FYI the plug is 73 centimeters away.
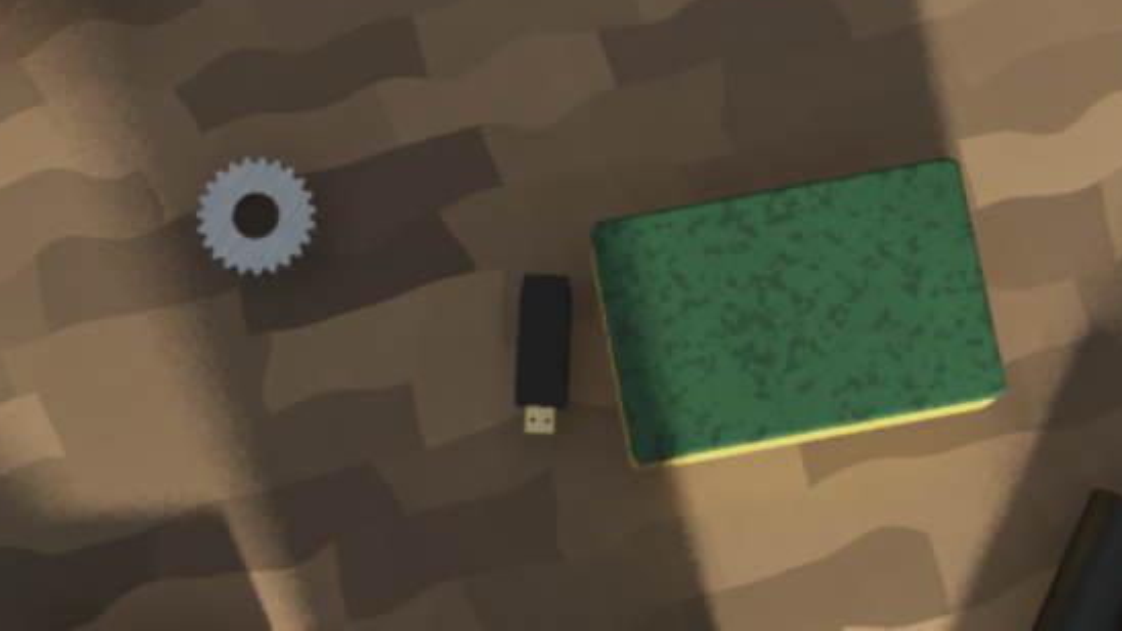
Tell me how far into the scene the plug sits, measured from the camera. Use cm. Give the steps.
Depth ≈ 73.0 cm, as given
Answer: 73.0 cm
